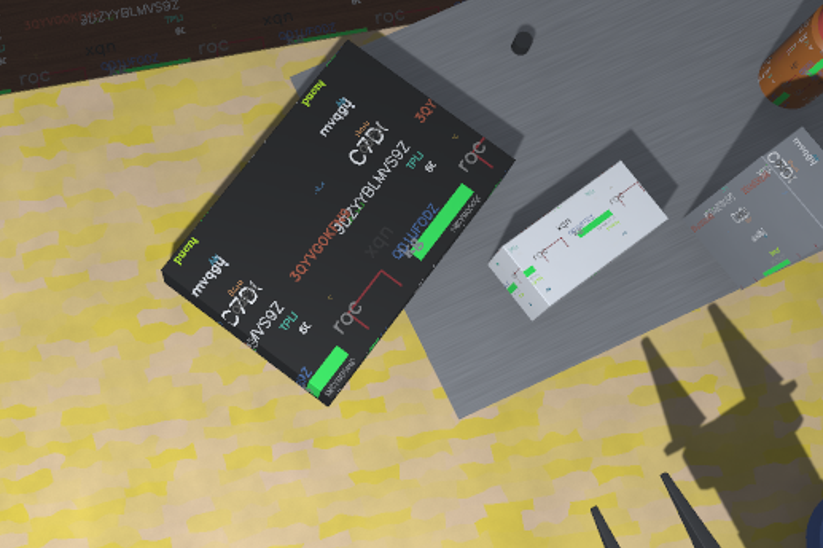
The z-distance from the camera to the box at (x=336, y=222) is 1.101 m.
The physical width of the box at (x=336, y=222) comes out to 0.193 m.
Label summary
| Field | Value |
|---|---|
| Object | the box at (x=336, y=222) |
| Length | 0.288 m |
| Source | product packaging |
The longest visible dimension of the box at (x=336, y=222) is 0.288 m.
